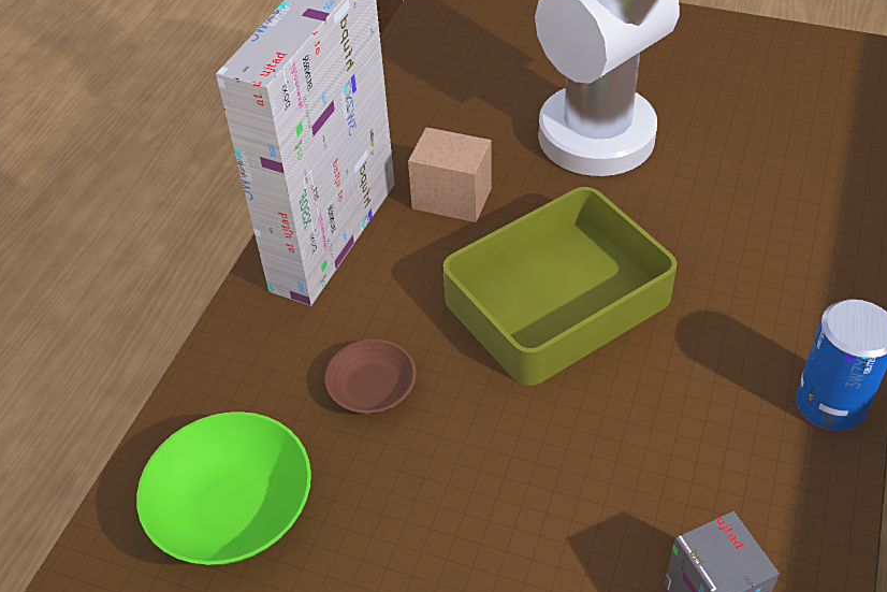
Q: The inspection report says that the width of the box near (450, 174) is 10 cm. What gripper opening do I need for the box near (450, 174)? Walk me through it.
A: Actual size ≈ 10.0 cm (from the question)
There's nothing to calculate: the width is 10.0 cm.
